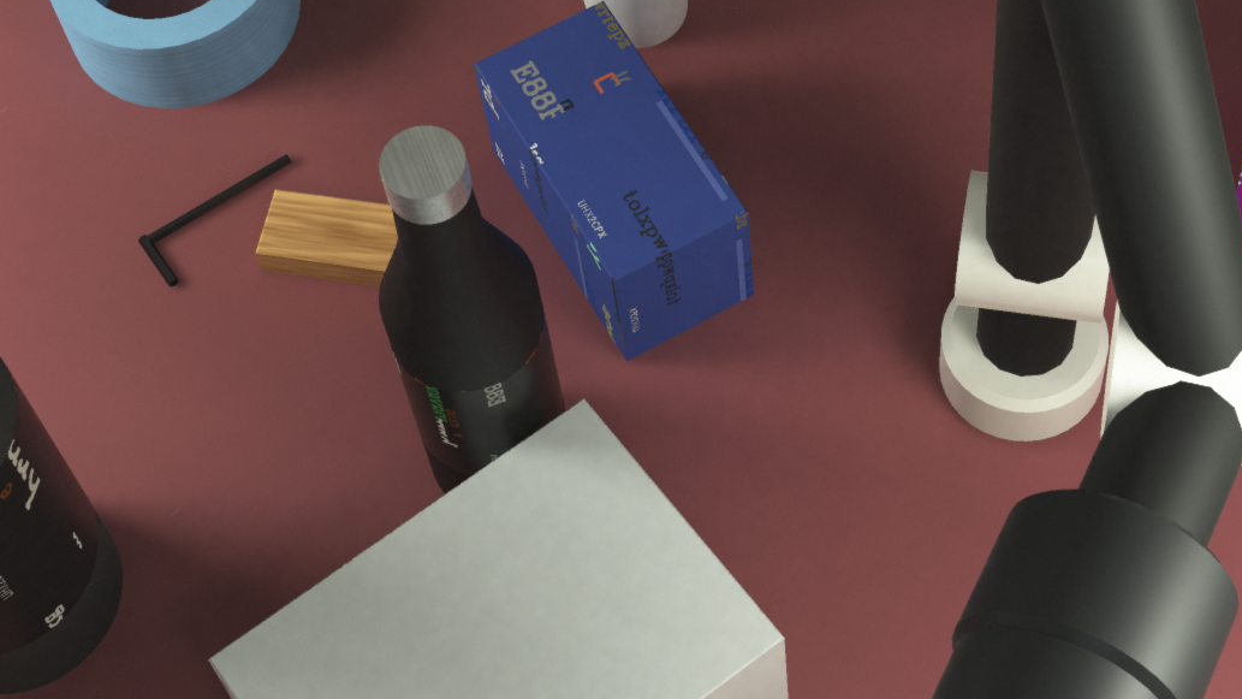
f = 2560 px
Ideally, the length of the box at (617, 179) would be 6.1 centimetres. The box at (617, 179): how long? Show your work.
Distance from the camera: about 110.2 cm
Edges: (529, 37), (707, 318)
Apparent size = sqrt((707 - 529)^2 + (318 - 37)^2) = 333 px
True size = distance from the camera * apparent size / focal length = 110.2 * 333 / 2560 = 14.3 cm
